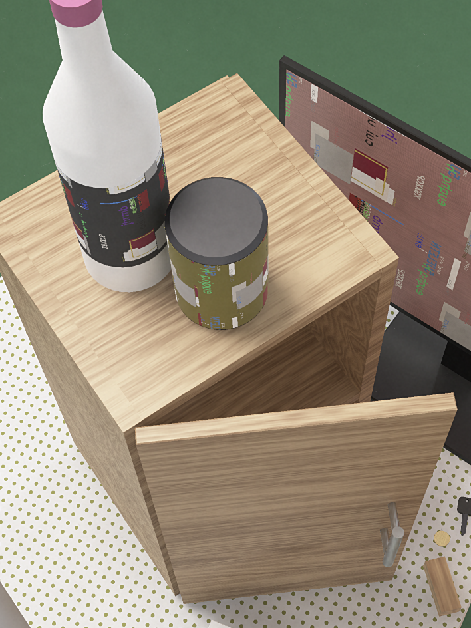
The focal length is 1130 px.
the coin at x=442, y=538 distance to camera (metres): 1.334
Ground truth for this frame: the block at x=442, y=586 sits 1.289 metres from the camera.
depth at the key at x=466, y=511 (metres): 1.346
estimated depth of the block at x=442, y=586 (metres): 1.289
